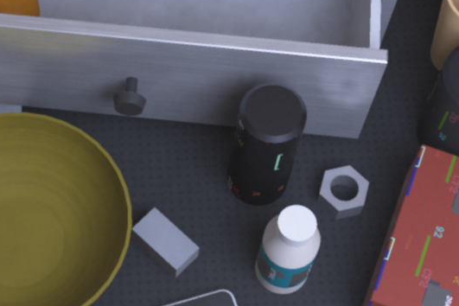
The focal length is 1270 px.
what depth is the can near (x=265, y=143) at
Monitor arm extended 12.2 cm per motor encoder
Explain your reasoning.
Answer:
Actual size ~ 5.2 cm
Edges: (234, 136), (297, 152)
Apparent size = sqrt((297 - 234)**2 + (152 - 136)**2) = 65 px
Depth = focal length * actual size / apparent size = 1270 * 5.2 / 65 = 101.6 cm
